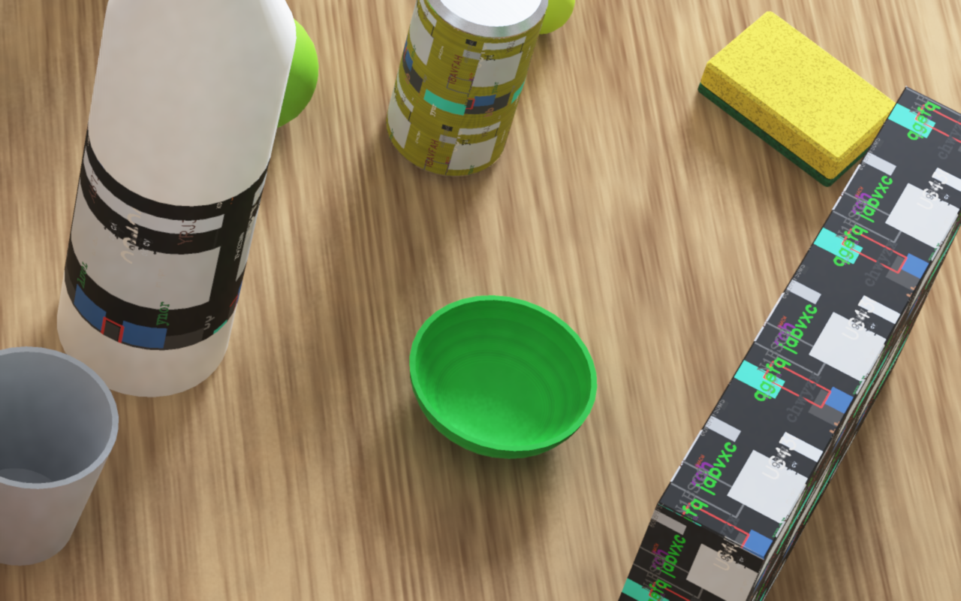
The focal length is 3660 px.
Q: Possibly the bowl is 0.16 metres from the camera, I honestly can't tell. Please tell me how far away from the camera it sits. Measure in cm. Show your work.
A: Real span ≈ 9.6 cm
Opposite edges: (410, 377), (596, 377)
Span in the image = 596 - 410 = 186 px
Distance = focal length * real span / span in the image = 3660 * 9.6 / 186 = 188.9 cm
